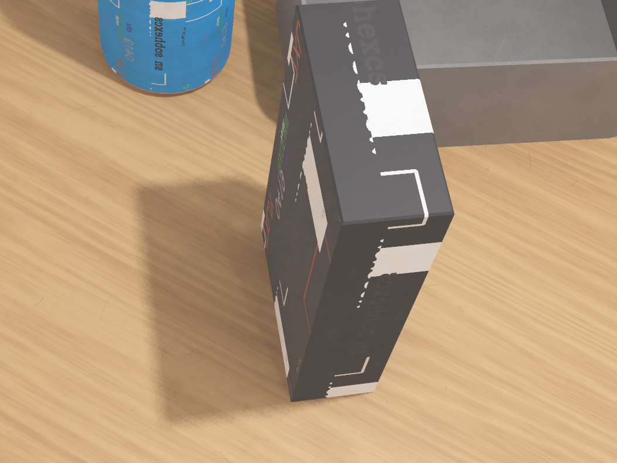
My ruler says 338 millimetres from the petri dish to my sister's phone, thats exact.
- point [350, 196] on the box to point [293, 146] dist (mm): 73
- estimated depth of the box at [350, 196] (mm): 374
